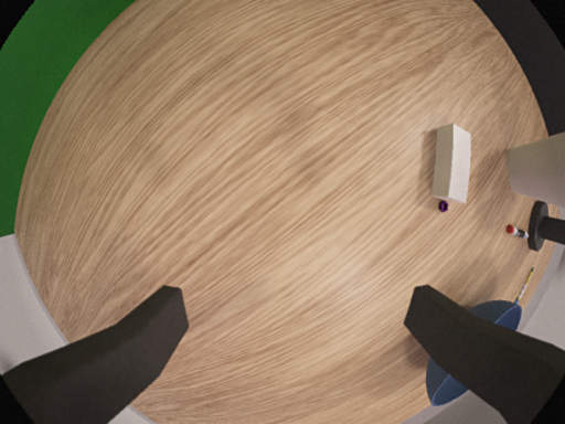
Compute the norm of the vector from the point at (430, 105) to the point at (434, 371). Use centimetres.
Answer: In the real scene, the point at (430, 105) and the point at (434, 371) are separated by 27.5 centimetres, point to point.
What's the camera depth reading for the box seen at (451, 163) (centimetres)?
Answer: The camera is separated from the box seen at (451, 163) by 12.2 centimetres.
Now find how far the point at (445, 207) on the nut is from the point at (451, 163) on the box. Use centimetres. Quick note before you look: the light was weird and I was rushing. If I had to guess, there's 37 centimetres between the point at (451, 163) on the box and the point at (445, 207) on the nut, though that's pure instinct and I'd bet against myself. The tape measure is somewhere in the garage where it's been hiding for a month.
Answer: From the point at (451, 163) on the box to the point at (445, 207) on the nut it is 4.6 centimetres.
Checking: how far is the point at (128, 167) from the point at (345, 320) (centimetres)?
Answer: The distance from the point at (128, 167) to the point at (345, 320) is 25 centimetres.
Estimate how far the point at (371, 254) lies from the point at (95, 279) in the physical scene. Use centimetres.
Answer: As the crow flies, the point at (95, 279) to the point at (371, 254) is 31.2 centimetres.
